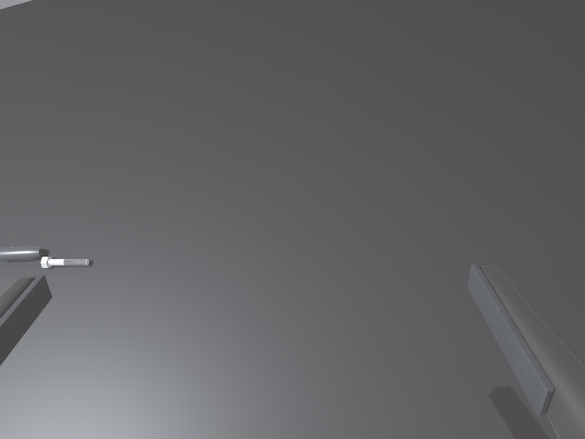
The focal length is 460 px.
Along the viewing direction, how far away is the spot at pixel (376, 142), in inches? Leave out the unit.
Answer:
16
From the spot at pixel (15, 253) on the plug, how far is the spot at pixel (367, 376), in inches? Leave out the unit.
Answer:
10
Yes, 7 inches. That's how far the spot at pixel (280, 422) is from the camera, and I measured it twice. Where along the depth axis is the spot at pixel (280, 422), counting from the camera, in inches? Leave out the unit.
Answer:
7
